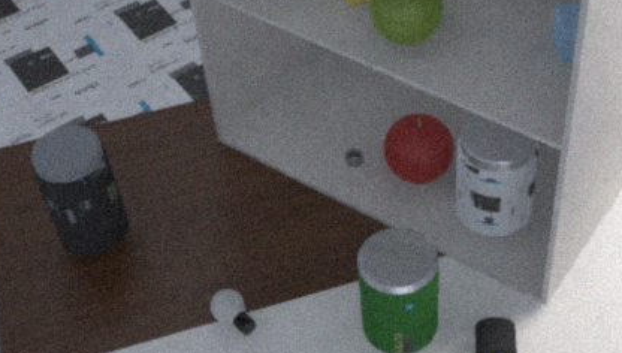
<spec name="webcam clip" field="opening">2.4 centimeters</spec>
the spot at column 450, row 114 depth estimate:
121.9 centimeters
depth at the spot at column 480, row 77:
93.7 centimeters
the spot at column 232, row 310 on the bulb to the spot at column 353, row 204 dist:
18.6 centimeters
